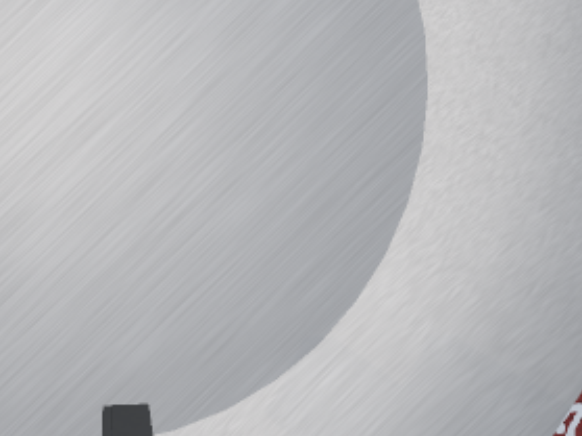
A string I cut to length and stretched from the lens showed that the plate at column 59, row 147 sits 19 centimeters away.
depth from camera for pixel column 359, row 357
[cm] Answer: 23.3 centimeters.
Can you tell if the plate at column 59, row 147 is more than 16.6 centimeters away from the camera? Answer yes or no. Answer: Yes.
